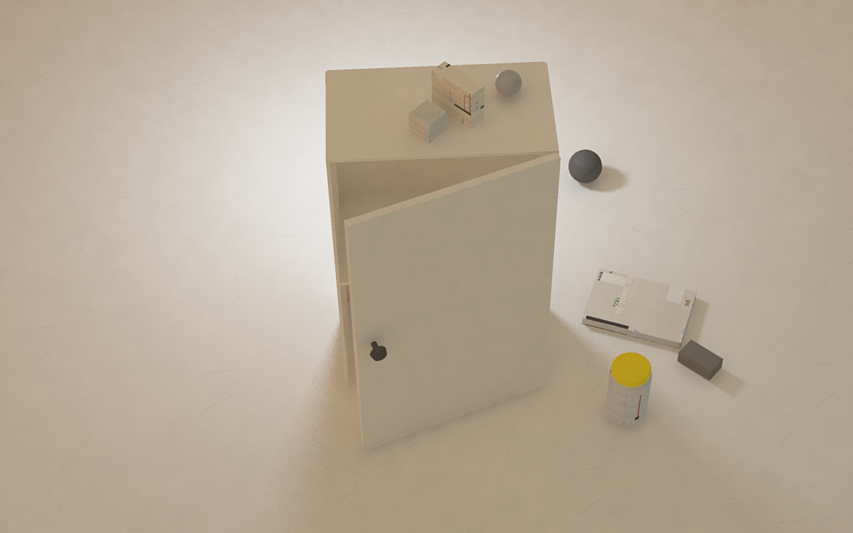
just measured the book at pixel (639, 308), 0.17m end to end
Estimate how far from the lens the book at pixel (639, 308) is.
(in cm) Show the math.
True size = 17.0 cm, as given
Endpoints: (590, 295), (687, 320)
Apparent size = sqrt((687 - 590)**2 + (320 - 295)**2) = 100 px
Focal length ~ 1600 px
Distance = focal length * true size / apparent size = 1600 * 17.0 / 100 = 272.0 cm
